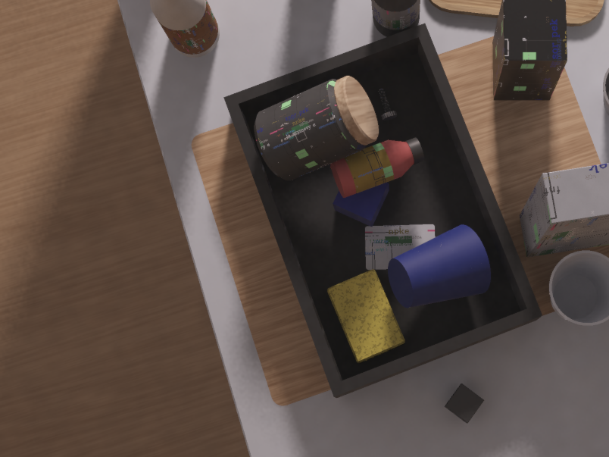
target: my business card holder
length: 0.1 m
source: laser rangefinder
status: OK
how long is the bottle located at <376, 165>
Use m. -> 0.11
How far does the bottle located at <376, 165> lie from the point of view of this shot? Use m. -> 1.59
